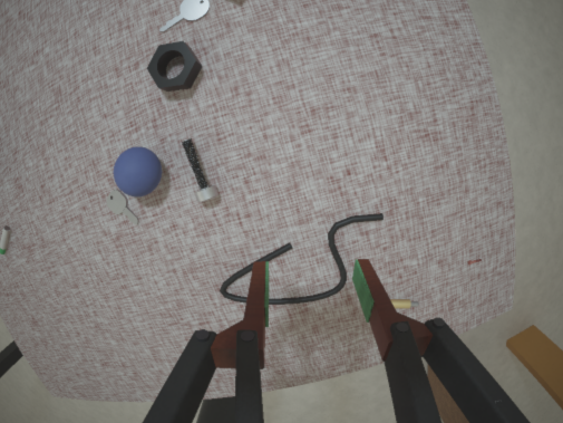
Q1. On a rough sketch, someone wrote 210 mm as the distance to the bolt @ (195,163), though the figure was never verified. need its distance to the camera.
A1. Approx. 237 mm.

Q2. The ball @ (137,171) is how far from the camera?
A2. Approx. 211 mm.

